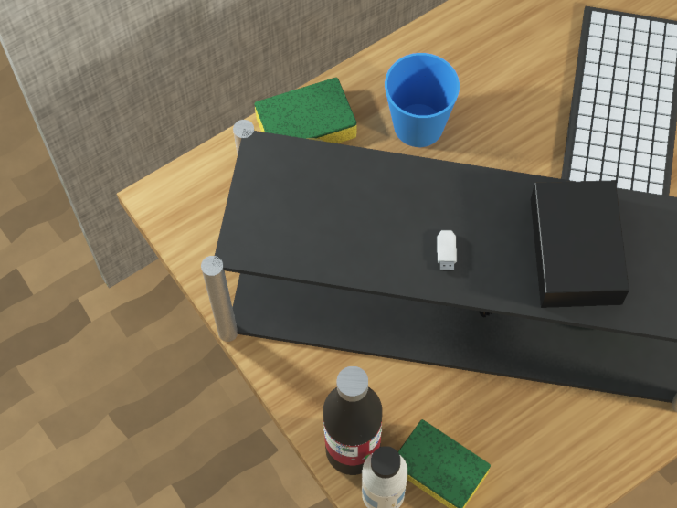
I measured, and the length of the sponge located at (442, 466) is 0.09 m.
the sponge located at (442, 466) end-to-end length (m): 0.09
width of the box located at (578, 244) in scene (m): 0.09
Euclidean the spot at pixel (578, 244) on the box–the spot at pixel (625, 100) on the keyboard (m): 0.37
